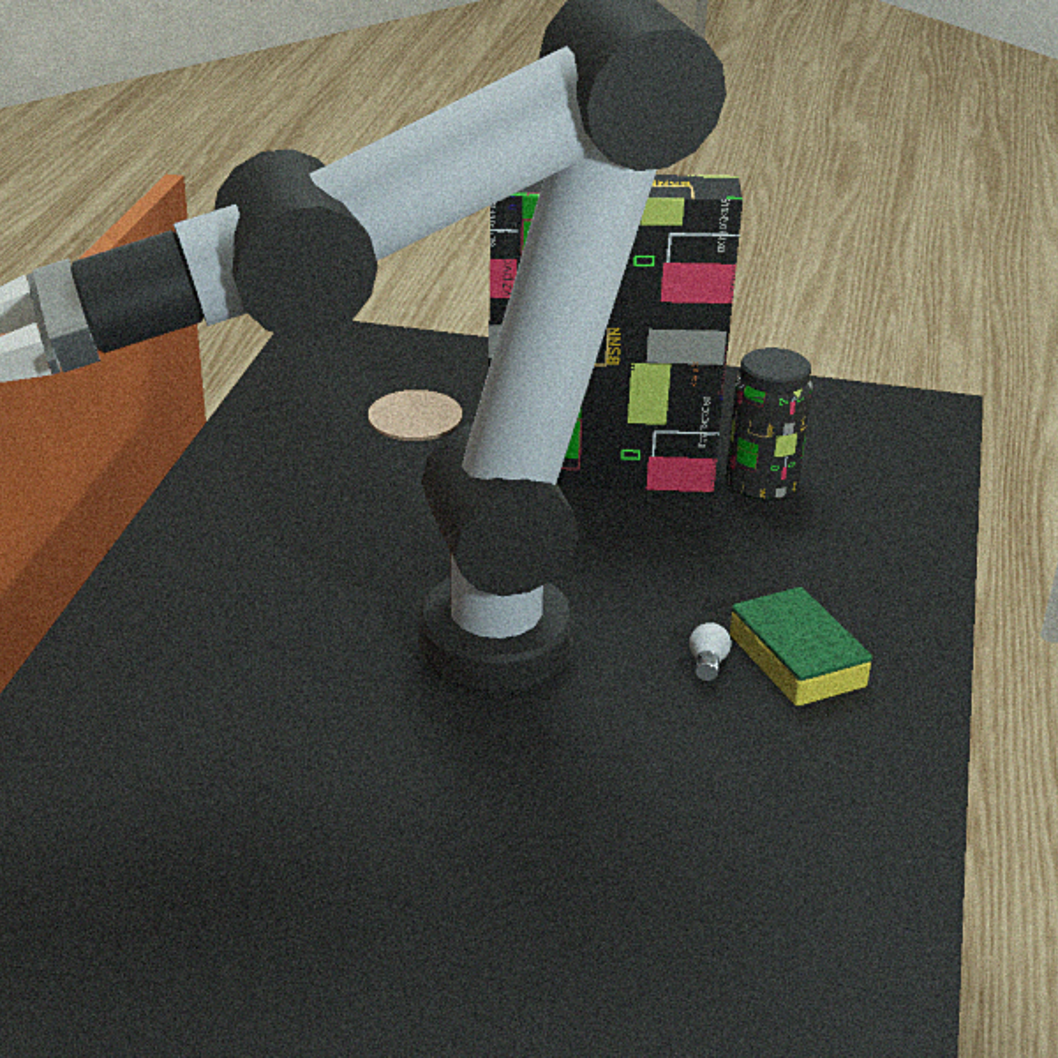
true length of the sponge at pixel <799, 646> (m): 0.1
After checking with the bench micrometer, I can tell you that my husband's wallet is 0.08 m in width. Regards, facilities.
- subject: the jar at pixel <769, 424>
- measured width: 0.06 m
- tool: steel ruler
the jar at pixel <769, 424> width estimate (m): 0.06
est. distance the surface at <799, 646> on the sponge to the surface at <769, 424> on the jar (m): 0.25
